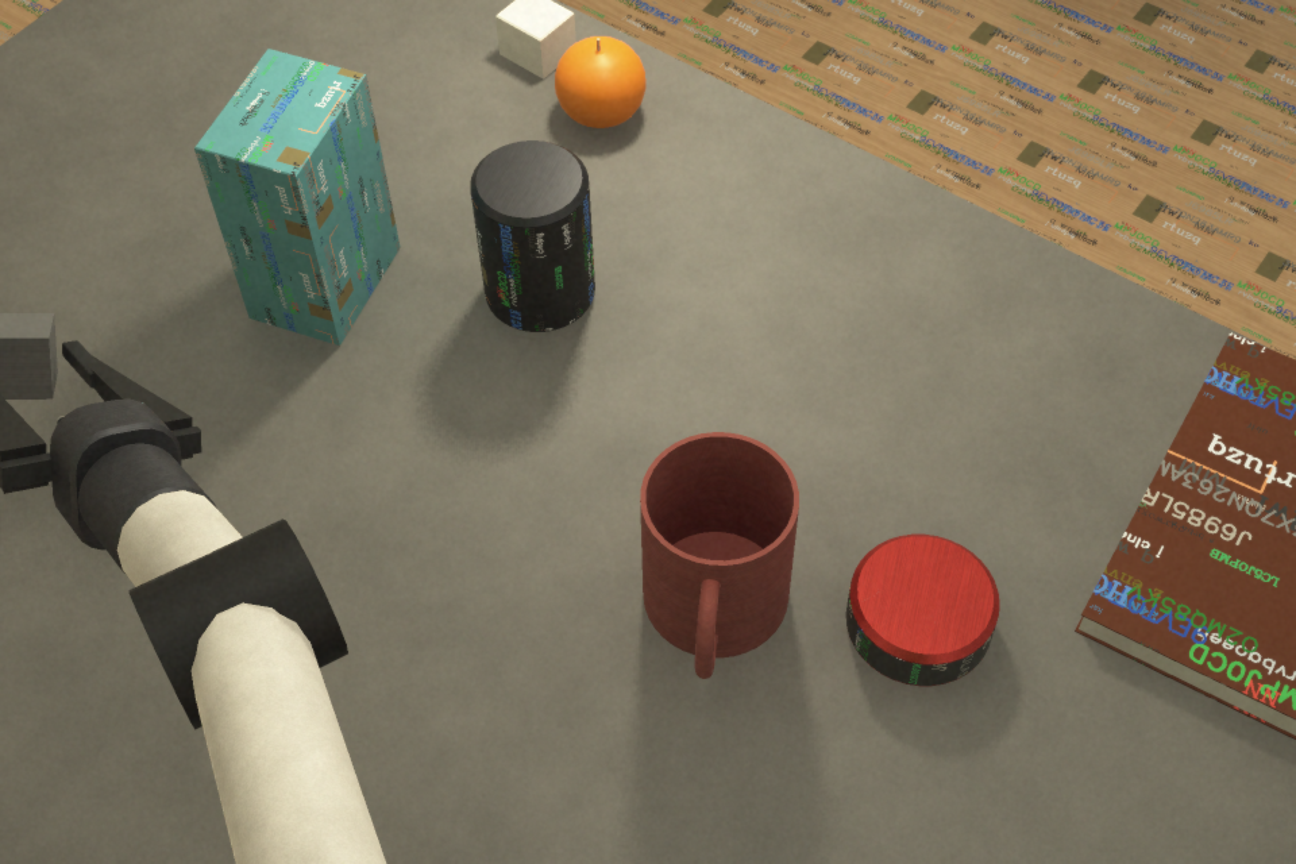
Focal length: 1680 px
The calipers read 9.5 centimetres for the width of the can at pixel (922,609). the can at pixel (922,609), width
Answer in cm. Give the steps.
Actual span ≈ 9.5 cm (as stated)
So the width is 9.5 cm.
